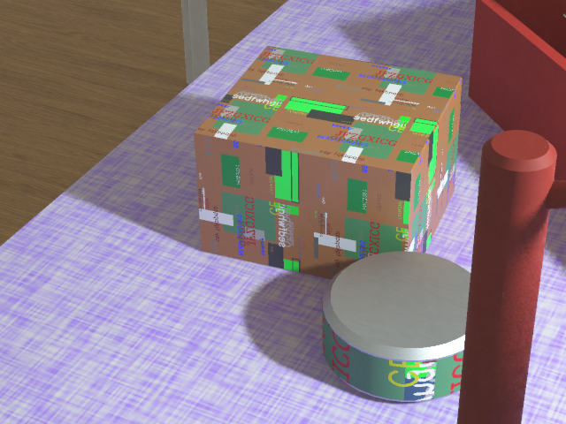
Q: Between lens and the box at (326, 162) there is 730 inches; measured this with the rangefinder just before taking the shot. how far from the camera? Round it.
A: Roughly 25 inches. The 730 inches figure must have the wrong number or unit.
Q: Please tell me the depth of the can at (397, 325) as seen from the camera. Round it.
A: around 23 inches
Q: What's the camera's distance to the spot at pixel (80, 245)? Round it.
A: around 28 inches
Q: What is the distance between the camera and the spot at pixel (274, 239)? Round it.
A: around 26 inches
